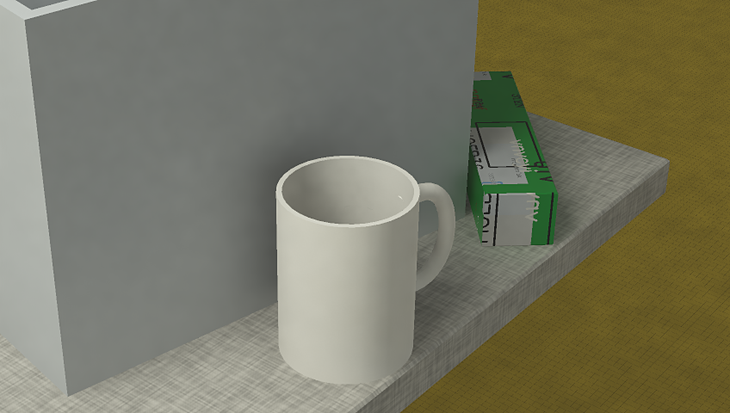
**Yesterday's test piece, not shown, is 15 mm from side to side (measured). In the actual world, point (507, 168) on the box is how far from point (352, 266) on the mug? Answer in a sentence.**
The straight-line distance between point (507, 168) on the box and point (352, 266) on the mug is 208 mm.

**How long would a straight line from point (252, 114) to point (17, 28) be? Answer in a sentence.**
As the crow flies, point (252, 114) to point (17, 28) is 153 mm.

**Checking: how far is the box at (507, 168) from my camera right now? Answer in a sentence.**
The camera sees the box at (507, 168) at a depth of 903 mm.

